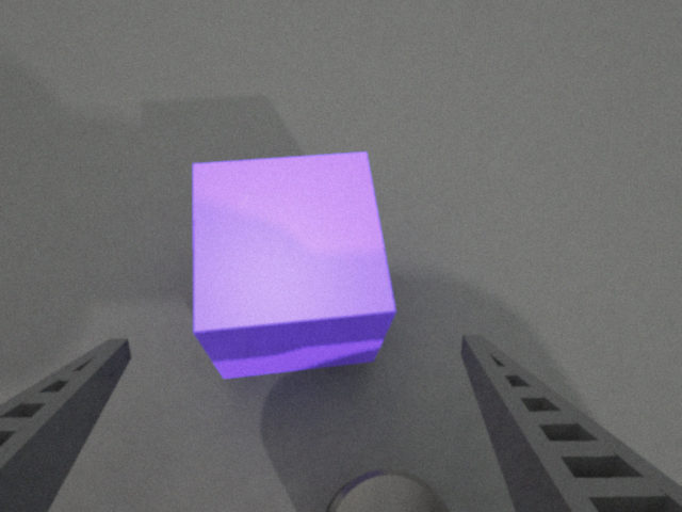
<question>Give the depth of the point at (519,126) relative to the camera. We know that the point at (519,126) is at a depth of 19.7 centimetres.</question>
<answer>19.7 centimetres</answer>
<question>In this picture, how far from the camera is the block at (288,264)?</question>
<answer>11.7 centimetres</answer>
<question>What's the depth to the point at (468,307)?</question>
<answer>16.2 centimetres</answer>
